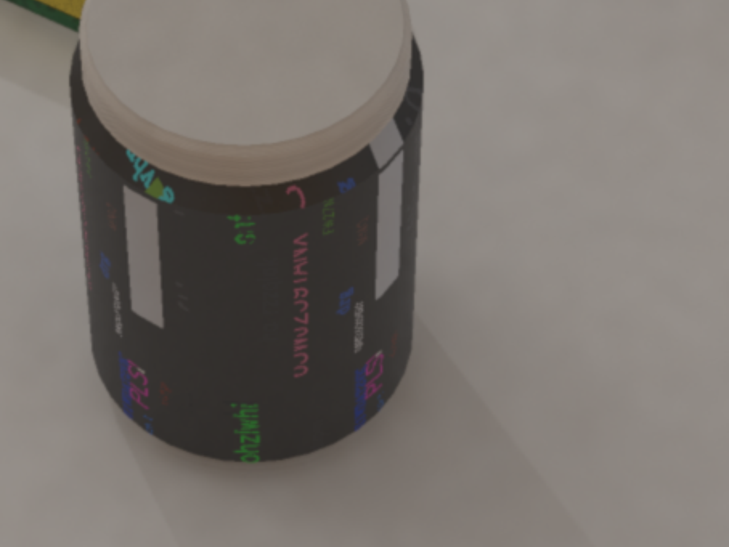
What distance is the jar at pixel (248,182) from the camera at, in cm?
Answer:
80.2
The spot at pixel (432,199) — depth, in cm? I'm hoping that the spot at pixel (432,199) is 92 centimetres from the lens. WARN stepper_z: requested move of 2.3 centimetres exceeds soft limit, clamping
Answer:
95.4
